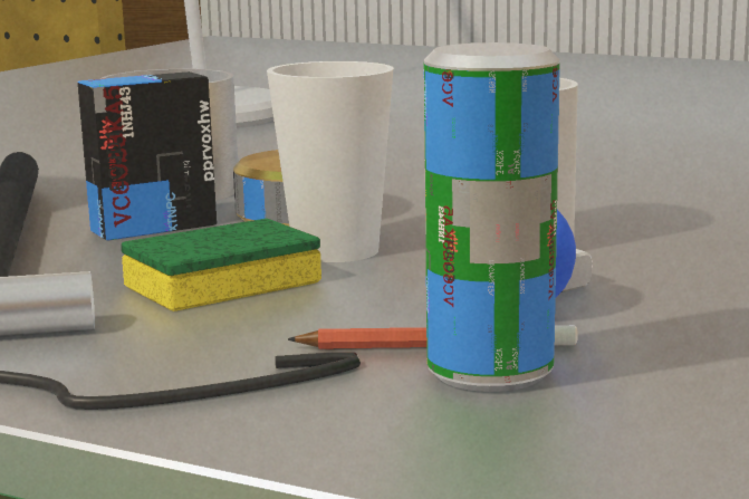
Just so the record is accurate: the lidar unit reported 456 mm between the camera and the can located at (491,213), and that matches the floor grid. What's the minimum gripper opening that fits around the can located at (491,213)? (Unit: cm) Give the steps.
Distance from the camera = 45.6 cm (from the question)
Edges: (425, 217), (556, 217)
Apparent span = 556 − 425 = 131 px
Focal length ≈ 1380 px
Physical span = distance from the camera × apparent span / focal length = 45.6 × 131 / 1380 = 4.3 cm
